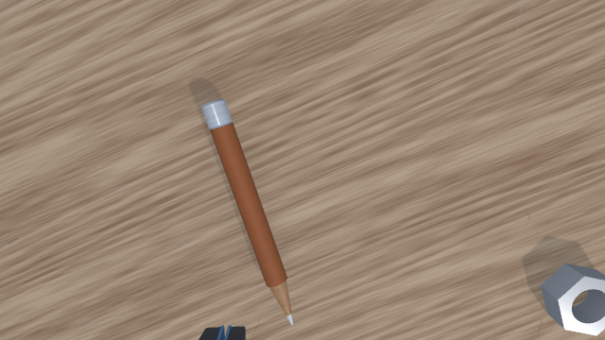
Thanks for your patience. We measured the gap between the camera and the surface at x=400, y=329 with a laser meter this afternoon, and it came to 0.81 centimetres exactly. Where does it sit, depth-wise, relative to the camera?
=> It looks closer to 24.7 centimetres, so I'd double-check that 0.81 centimetres.
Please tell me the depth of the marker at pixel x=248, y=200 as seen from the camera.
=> 21.8 centimetres
